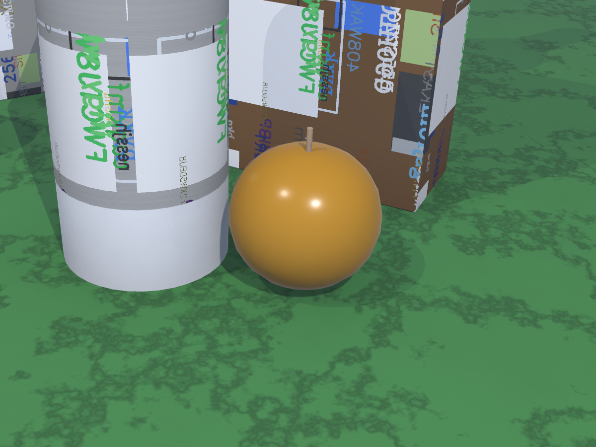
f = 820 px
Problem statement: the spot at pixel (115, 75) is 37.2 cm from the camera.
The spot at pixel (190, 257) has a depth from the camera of 43.2 cm.
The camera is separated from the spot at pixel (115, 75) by 37.2 cm.
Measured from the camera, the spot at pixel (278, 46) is 50.8 cm away.
